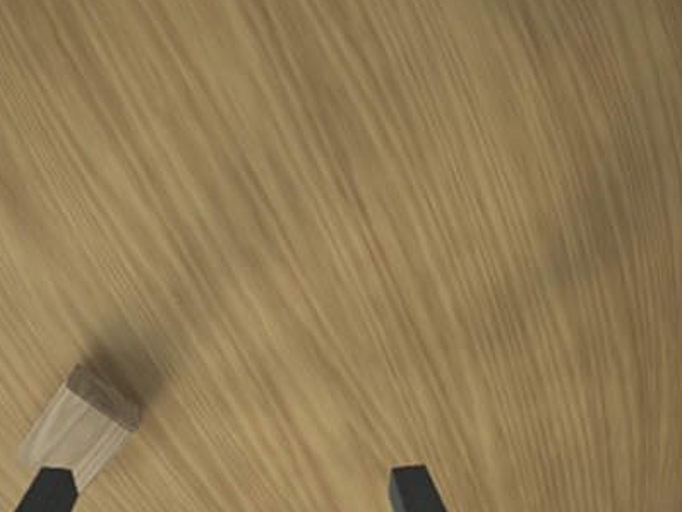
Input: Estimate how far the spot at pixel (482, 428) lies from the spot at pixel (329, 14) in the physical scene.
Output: 14 centimeters
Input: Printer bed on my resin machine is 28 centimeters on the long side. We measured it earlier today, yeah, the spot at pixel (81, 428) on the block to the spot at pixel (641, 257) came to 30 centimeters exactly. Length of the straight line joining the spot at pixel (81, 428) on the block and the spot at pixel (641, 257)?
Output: 30 centimeters
